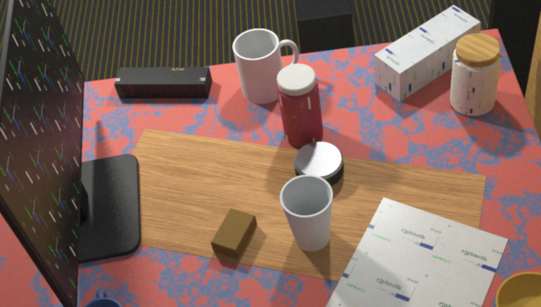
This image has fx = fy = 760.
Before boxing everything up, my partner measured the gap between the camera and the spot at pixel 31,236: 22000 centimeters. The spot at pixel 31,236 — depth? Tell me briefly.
22000 centimeters can't be right. It looks like about 97.8 centimeters.
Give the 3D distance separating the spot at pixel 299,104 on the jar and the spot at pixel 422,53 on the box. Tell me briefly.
I get 26.8 centimeters.
